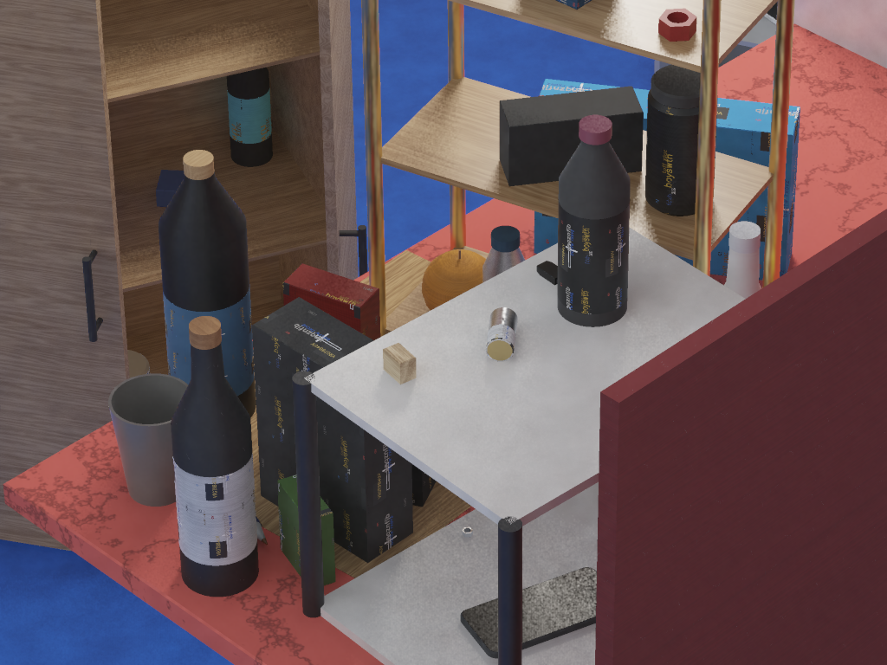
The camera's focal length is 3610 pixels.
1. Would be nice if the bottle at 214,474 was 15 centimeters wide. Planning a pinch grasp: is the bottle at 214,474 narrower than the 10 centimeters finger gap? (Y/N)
Y.
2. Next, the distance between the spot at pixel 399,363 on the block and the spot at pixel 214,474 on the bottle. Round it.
24 centimeters.
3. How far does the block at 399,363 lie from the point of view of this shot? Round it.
329 centimeters.
